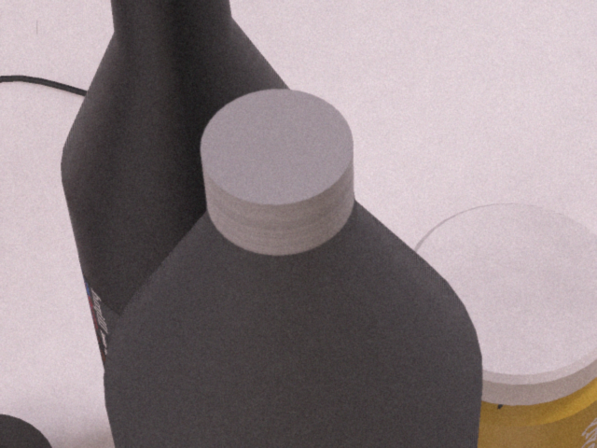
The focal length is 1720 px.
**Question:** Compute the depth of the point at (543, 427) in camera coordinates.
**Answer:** 0.502 m.

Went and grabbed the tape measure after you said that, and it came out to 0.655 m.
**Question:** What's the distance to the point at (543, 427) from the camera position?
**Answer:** 0.655 m.

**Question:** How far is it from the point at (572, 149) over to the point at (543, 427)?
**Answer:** 0.339 m.

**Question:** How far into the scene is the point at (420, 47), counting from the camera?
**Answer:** 1.02 m.

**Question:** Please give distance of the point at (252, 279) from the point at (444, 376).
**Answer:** 0.074 m.

